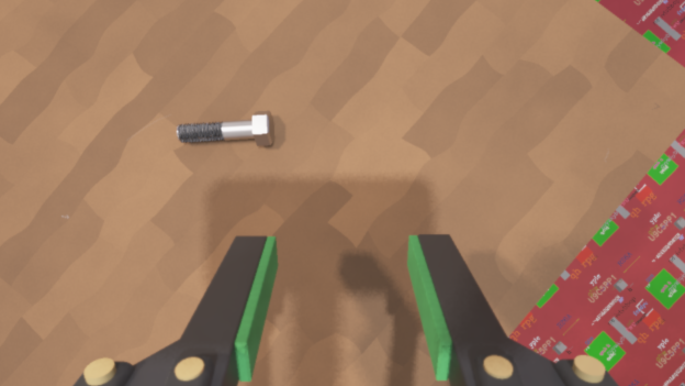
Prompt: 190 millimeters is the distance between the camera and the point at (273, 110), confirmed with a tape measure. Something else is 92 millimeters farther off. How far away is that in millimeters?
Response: 282 millimeters.

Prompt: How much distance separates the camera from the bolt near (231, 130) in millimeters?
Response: 180 millimeters.

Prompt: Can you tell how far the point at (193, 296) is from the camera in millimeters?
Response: 184 millimeters.

